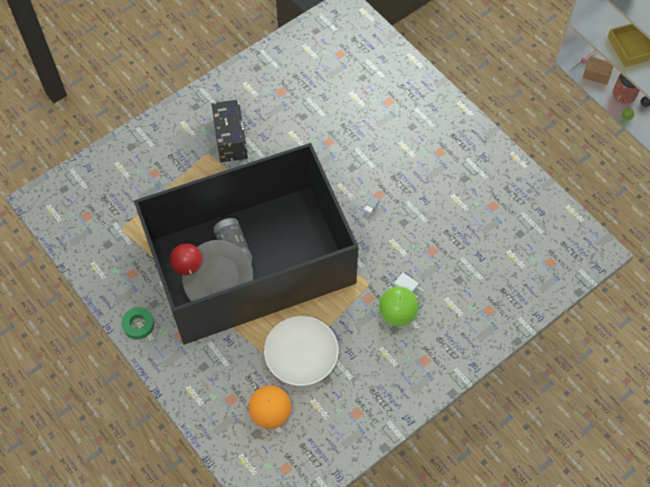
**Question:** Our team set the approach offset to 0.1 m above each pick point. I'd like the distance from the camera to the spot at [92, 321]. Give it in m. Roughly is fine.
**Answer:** roughly 3.1 m

